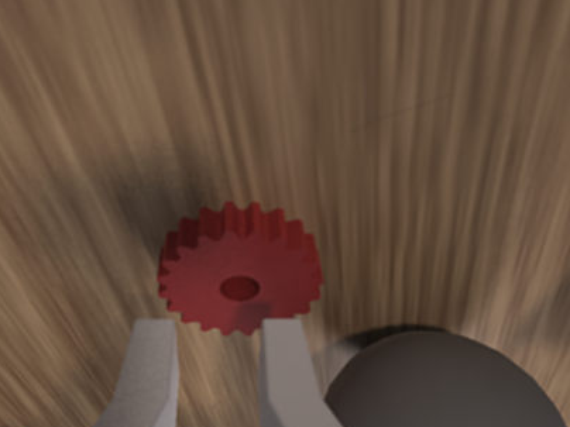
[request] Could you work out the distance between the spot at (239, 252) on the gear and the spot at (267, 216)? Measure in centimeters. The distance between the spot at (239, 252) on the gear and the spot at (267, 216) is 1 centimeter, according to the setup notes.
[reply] 1 centimeter
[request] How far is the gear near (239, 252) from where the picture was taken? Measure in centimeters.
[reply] 10.6 centimeters
